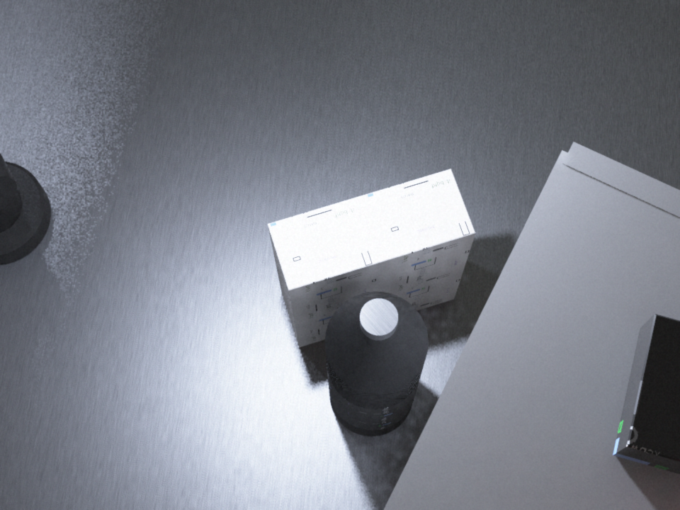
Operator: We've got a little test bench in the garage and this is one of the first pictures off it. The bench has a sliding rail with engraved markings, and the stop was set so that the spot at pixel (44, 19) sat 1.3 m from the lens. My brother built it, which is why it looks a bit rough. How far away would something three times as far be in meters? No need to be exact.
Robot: 3.9 m
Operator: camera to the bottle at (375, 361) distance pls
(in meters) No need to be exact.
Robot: 0.9 m
